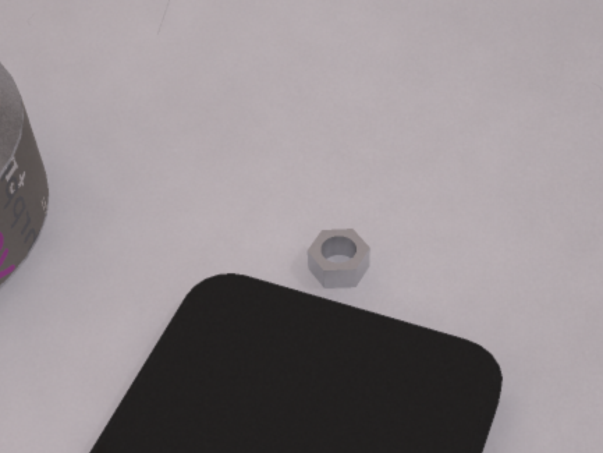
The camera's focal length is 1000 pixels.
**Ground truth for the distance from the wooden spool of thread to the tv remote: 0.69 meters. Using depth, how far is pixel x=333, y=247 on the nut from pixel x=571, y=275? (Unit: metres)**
0.056 meters

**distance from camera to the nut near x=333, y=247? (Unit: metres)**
0.241 meters

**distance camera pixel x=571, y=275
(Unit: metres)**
0.236 meters

